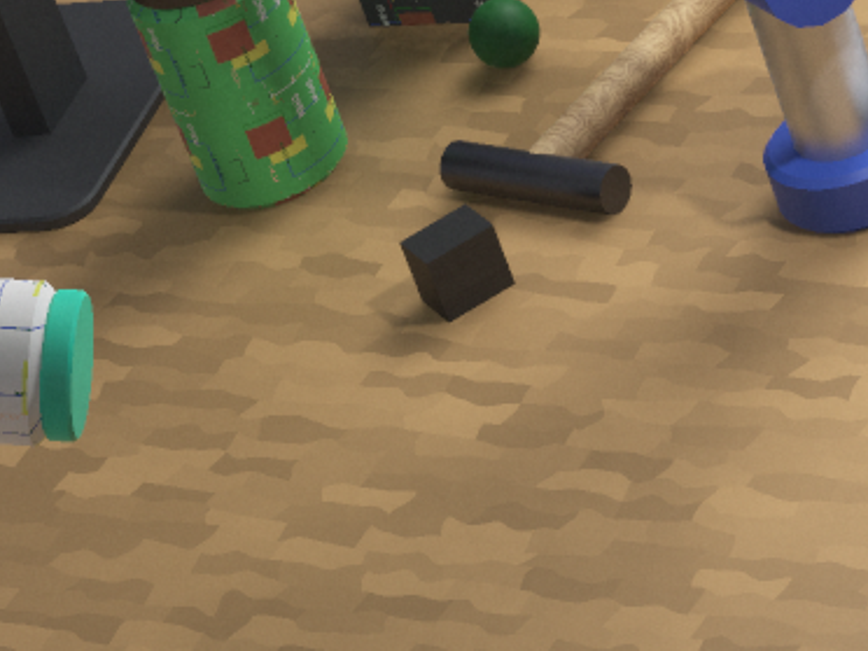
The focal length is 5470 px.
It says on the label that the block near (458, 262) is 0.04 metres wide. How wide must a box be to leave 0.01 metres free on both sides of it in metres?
0.06 metres.
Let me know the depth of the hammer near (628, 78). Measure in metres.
Around 2.42 metres.
